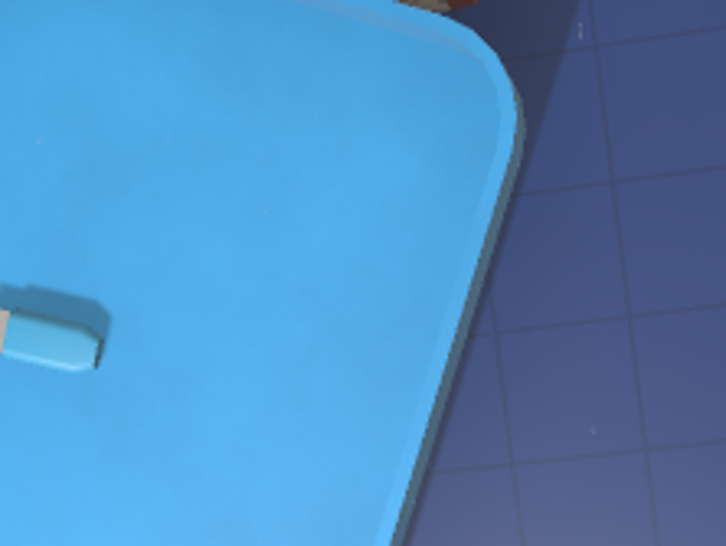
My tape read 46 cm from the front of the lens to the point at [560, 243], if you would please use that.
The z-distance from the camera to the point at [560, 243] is 46 cm.
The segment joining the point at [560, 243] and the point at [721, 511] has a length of 10 cm.
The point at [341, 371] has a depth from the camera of 47 cm.
